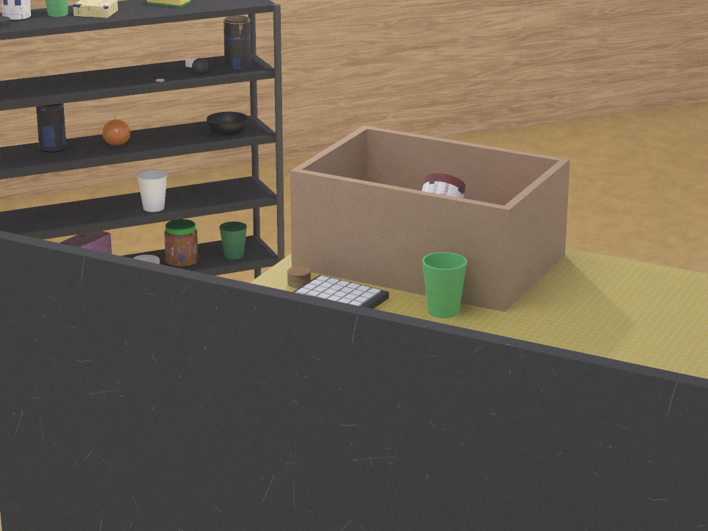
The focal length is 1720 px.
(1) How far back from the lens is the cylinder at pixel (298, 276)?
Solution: 9 ft.
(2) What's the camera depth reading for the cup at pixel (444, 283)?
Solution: 8.6 ft.
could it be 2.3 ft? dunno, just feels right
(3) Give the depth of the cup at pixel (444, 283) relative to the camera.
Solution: 8.6 ft.
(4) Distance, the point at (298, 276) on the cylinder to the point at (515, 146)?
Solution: 10.5 ft.
